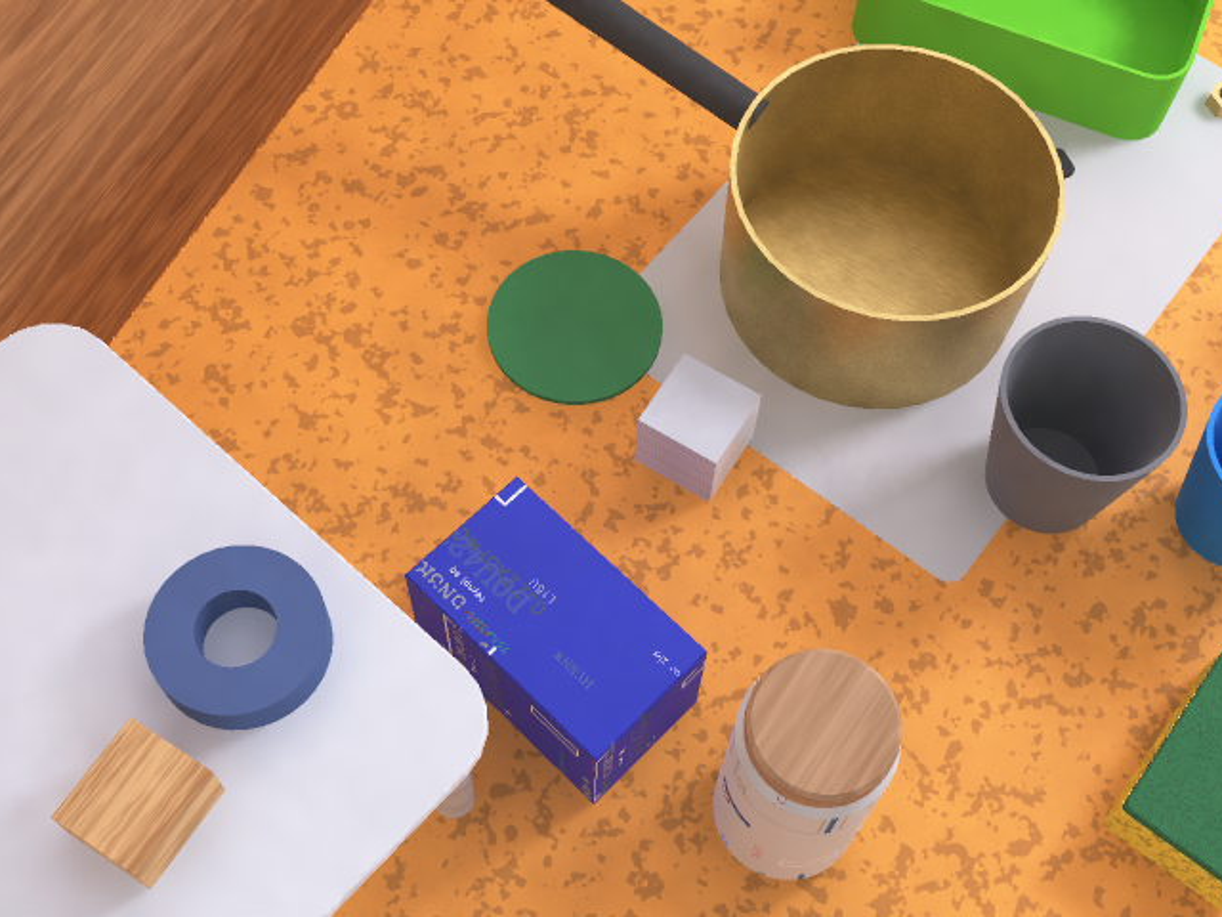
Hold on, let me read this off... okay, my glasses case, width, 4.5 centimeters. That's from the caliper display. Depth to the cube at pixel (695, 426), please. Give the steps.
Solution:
Real size ≈ 5.2 cm
Edges: (651, 401), (740, 452)
Apparent size = √((740 - 651)² + (452 - 401)²) = 103 px
Focal length ≈ 1640 px
Distance = focal length · real size / apparent size = 1640 · 5.2 / 103 = 82.8 cm
